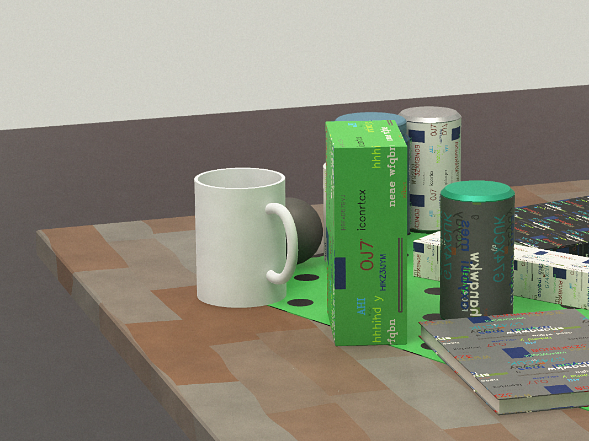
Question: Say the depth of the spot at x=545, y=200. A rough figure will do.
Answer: 2.5 meters

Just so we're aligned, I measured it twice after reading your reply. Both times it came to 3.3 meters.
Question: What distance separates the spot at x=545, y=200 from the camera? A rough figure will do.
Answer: 3.3 meters

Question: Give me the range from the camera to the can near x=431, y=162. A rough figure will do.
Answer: 3.1 meters

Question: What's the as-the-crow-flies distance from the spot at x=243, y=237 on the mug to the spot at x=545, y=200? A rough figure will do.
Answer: 0.7 meters

